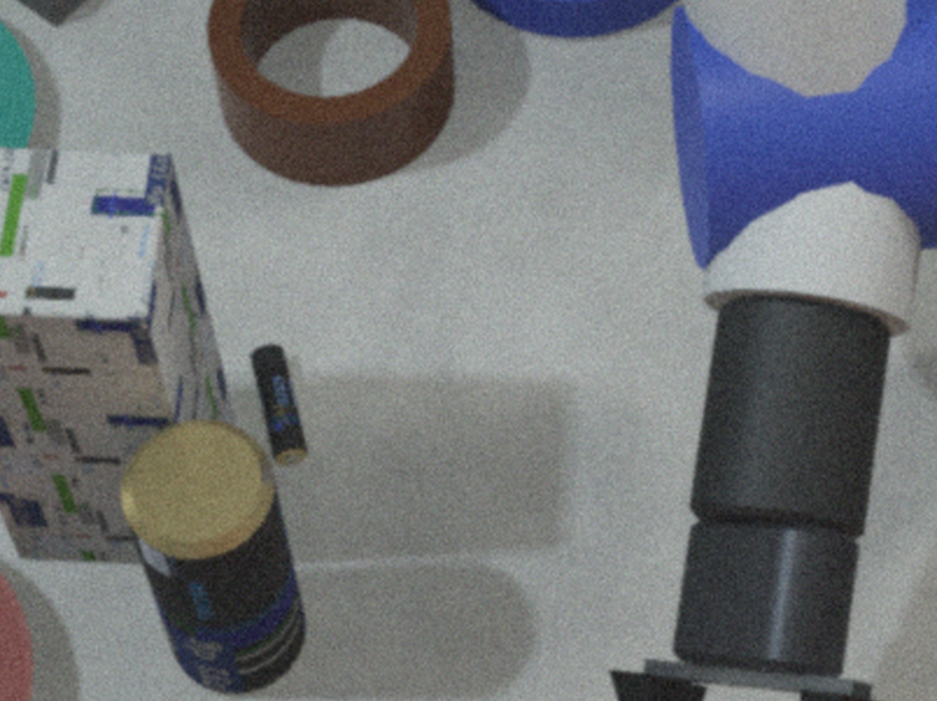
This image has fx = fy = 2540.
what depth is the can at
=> 0.87 m.
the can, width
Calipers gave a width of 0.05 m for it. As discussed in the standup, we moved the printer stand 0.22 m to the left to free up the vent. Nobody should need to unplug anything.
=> 0.05 m.
